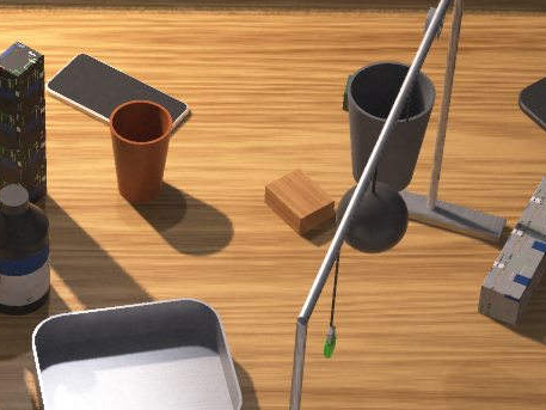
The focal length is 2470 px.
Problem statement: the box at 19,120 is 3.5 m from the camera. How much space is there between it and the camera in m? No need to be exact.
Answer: 3.5 m
